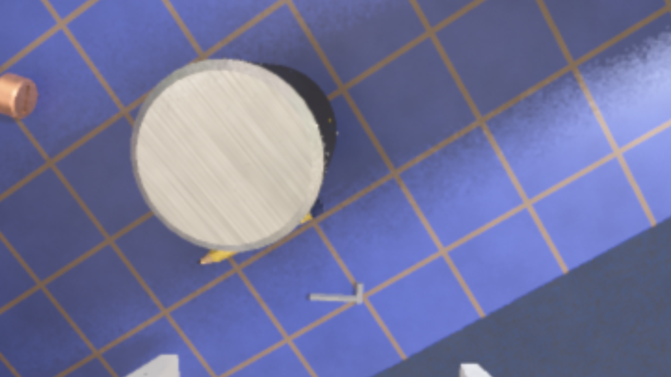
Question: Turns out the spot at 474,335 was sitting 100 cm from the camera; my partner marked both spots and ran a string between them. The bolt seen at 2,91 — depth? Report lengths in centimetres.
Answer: 23.5 cm

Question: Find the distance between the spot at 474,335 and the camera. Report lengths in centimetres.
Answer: 100 cm

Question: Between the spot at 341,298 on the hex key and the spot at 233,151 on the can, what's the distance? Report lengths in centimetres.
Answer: 12.8 cm

